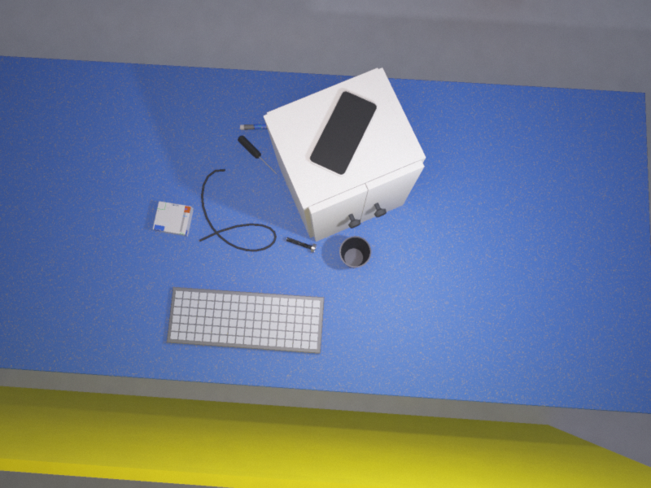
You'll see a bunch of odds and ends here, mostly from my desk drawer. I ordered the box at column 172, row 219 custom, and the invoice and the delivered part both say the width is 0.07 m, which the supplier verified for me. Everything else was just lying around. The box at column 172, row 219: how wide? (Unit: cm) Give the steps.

True size = 7.0 cm (your figure)
No estimate is needed, so the answer is 7.0 cm.
